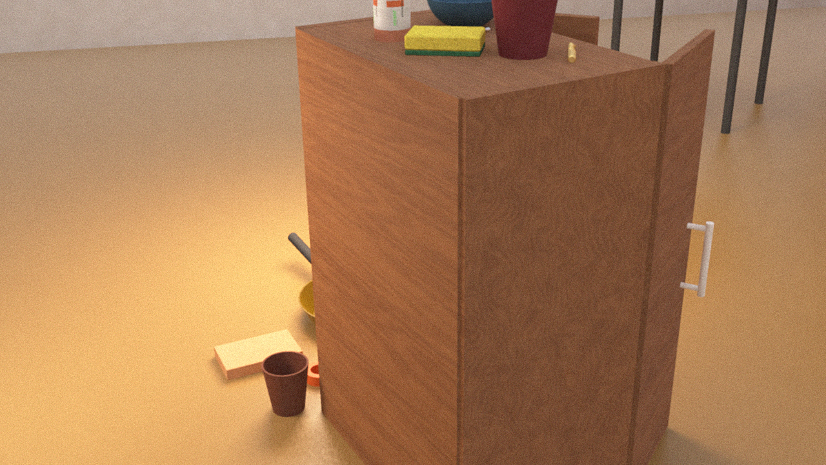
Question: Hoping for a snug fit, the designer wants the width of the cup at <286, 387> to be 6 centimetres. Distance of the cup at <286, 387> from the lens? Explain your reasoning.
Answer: True size ≈ 6.5 cm
Endpoints: (266, 383), (306, 383)
Size in the image = 306 - 266 = 40 px
Focal length ≈ 910 px
Depth = focal length × true size / size in the image = 910 × 6.5 / 40 = 147.9 cm
